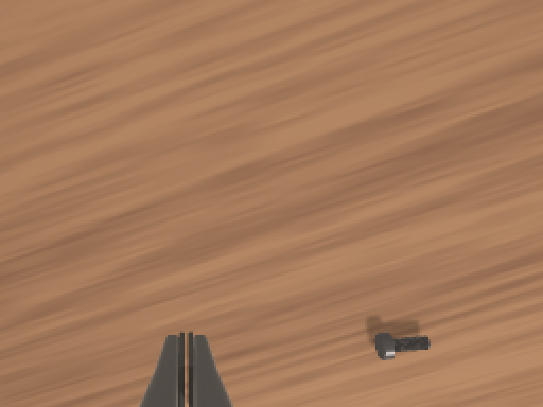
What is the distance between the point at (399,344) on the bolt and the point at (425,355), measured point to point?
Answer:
2.6 cm
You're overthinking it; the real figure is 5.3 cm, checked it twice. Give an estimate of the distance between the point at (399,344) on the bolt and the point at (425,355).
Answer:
5.3 cm
